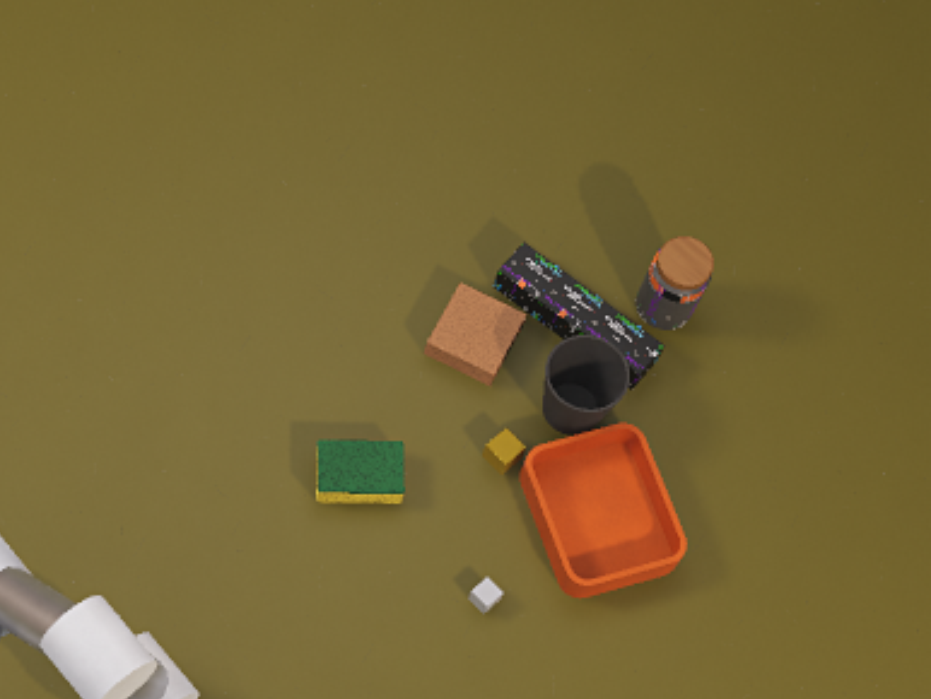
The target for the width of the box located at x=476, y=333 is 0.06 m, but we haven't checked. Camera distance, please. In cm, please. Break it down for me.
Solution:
True size ≈ 7.6 cm
Opposite edges: (442, 317), (507, 349)
Apparent size = √((507 − 442)² + (349 − 317)²) = 72 px
Focal length ≈ 2200 px
Depth = focal length × true size ÷ apparent size = 2200 × 7.6 ÷ 72 = 232.2 cm
